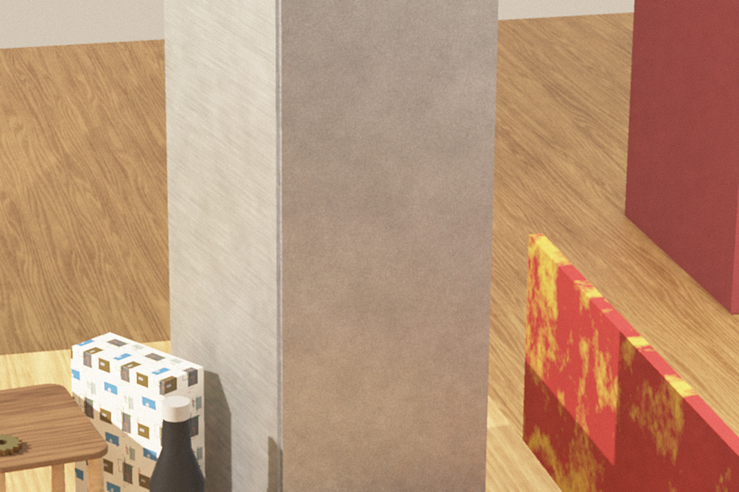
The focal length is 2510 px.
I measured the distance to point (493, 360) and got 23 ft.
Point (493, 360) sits 23 ft from the camera.
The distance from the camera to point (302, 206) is 11.8 ft.
